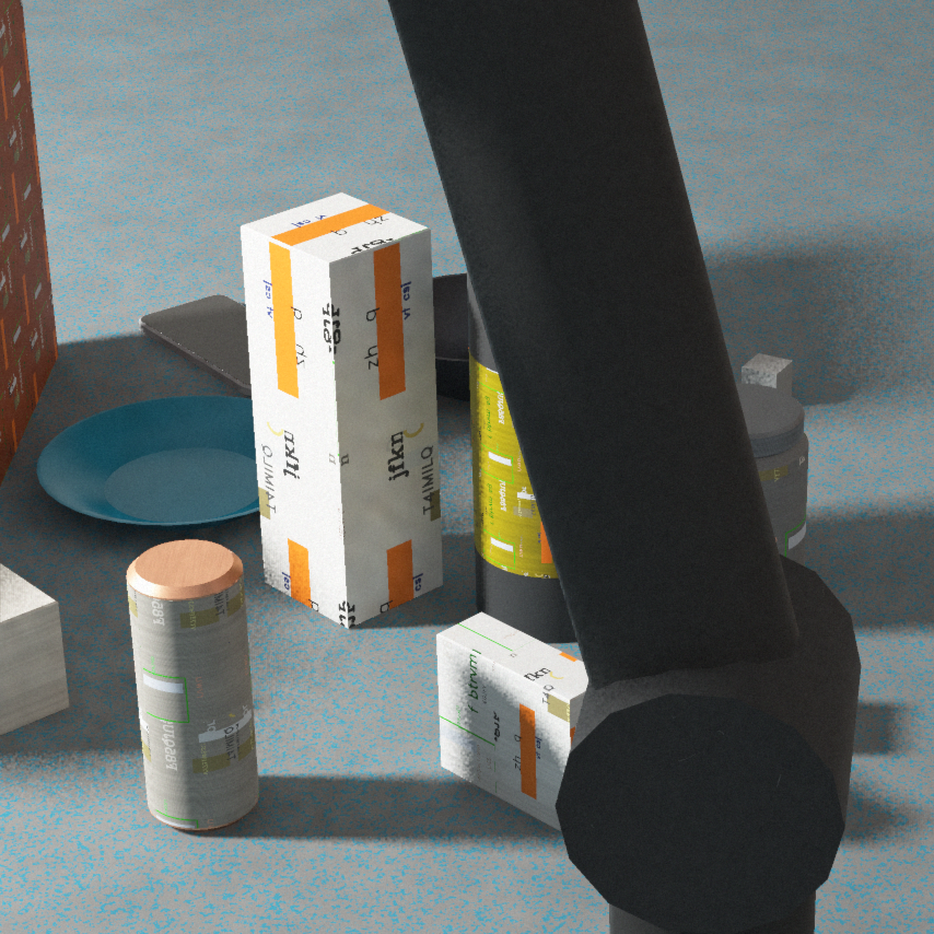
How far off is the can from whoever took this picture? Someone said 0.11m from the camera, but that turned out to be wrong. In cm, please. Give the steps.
True size ≈ 5.2 cm
Edges: (137, 690), (250, 681)
Apparent size = √((250 − 137)² + (690 − 681)²) = 113 px
Focal length ≈ 2780 px
Distance from the camera = focal length × true size / apparent size = 2780 × 5.2 / 113 = 127.9 cm
